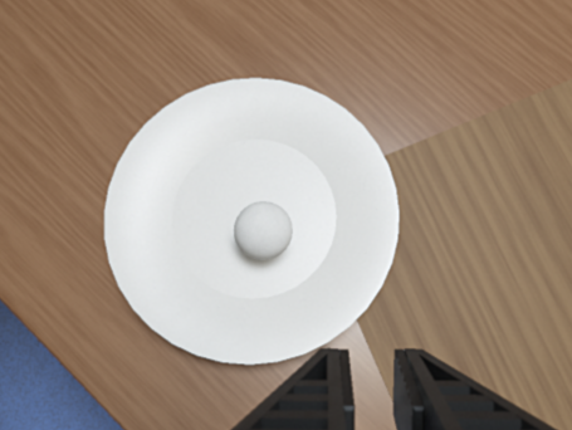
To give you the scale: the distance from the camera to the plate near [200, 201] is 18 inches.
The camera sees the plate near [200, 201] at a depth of 18 inches.
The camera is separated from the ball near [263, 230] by 16 inches.
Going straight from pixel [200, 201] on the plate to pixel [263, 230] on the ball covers 3 inches.
